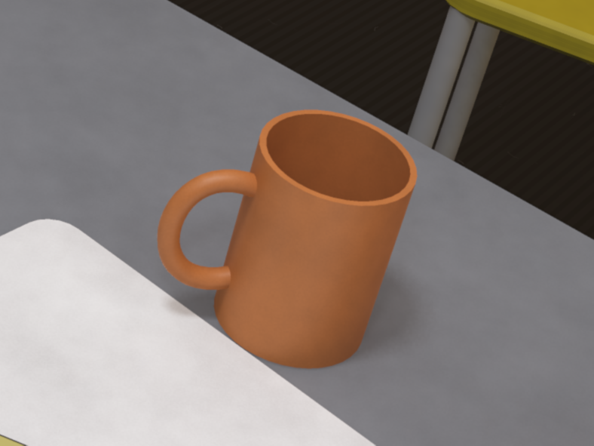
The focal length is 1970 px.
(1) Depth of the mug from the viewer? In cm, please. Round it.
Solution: 83
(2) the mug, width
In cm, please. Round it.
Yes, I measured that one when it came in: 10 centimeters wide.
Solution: 10
